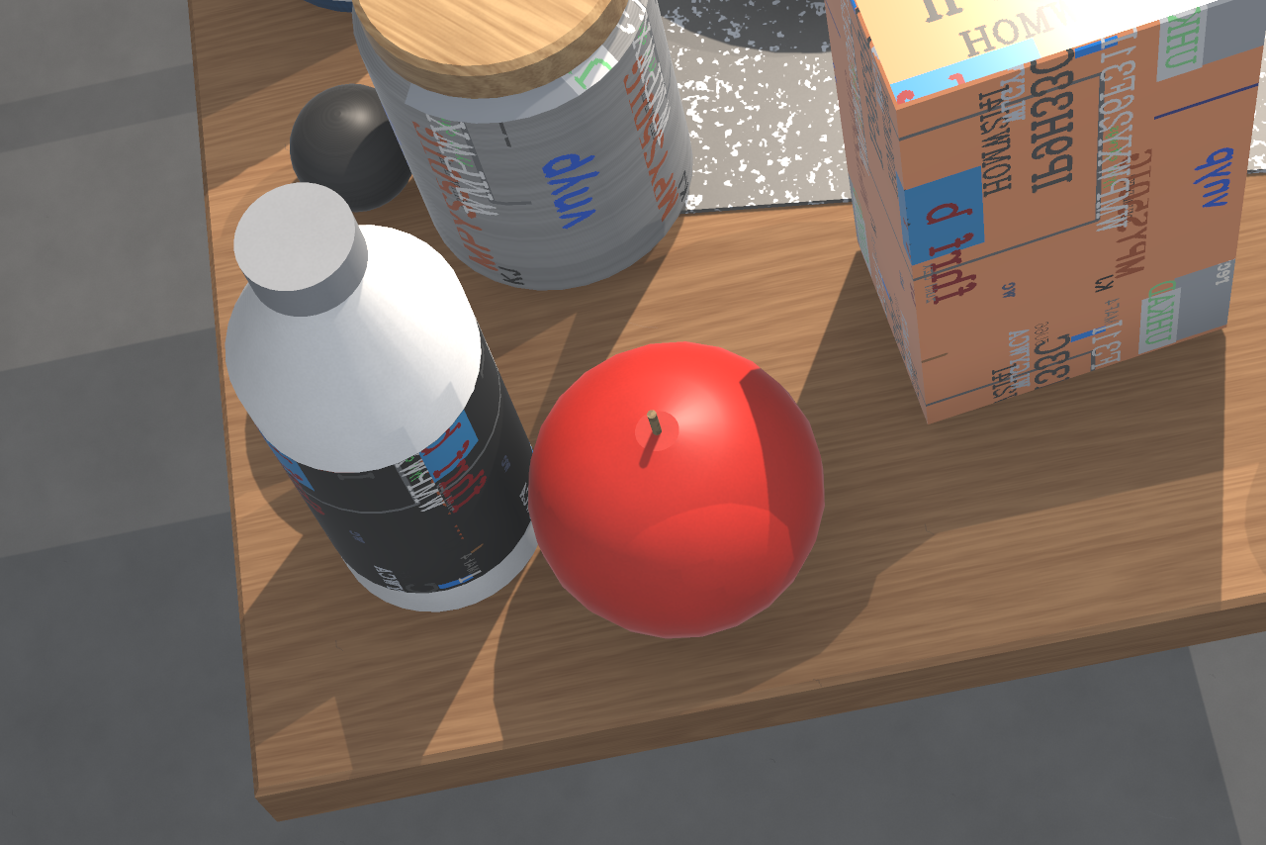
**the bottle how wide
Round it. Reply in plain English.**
Width-wise, the bottle comes in at 6cm.

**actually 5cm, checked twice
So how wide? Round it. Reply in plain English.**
Edge to edge, the bottle spans 5cm.

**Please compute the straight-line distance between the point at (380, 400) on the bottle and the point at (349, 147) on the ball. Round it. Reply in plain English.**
The segment joining the point at (380, 400) on the bottle and the point at (349, 147) on the ball has a length of 13cm.

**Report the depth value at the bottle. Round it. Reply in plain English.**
The z-distance from the camera to the bottle is 51cm.

